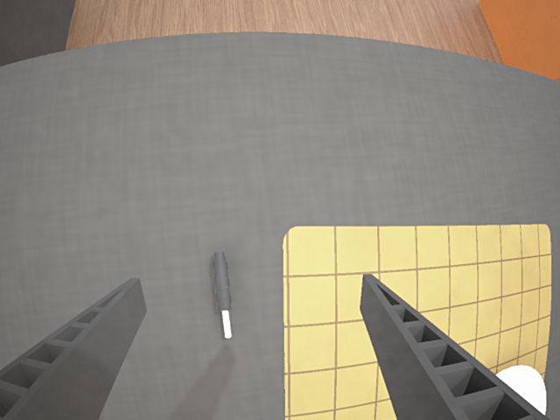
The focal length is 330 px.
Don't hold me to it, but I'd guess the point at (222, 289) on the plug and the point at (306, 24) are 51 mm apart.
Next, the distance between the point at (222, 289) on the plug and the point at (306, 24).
Around 1383 mm, point to point.

